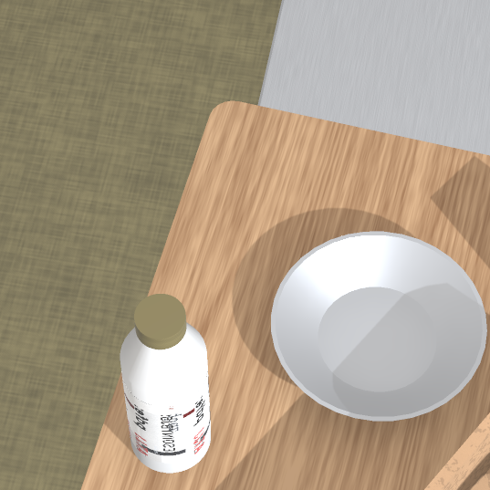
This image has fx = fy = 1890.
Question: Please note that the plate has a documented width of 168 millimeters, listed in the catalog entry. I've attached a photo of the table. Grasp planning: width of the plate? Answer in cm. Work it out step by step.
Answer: Real size = 16.8 cm, as given
No estimate is needed, so the answer is 16.8 cm.
